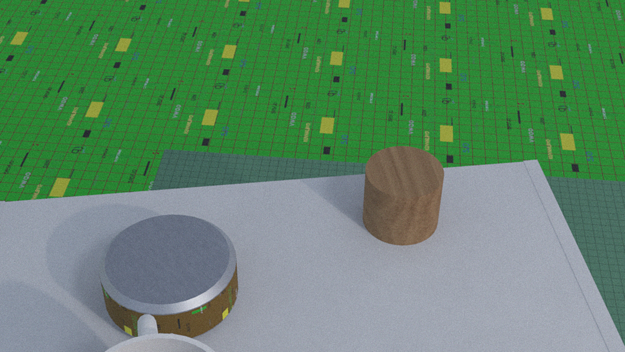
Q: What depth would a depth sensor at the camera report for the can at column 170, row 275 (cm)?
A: 57.8
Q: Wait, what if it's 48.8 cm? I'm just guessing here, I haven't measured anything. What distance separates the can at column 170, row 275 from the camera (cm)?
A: 57.8
